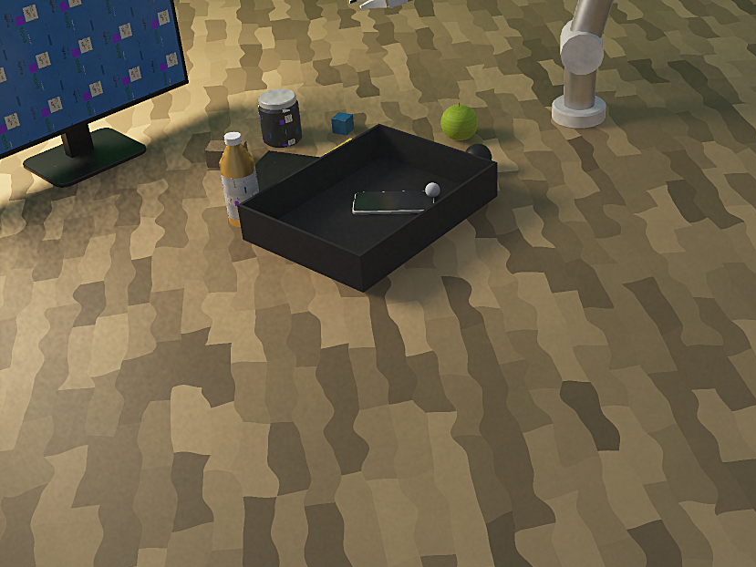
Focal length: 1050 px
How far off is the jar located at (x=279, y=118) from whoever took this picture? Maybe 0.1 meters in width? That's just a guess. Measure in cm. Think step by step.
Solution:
Real size ≈ 8.3 cm
Edges: (260, 120), (299, 115)
Size in pixels = √((299 - 260)² + (120 - 115)²) = 39 px
Depth = focal length · real size / size in pixels = 1050 · 8.3 / 39 = 223.5 cm
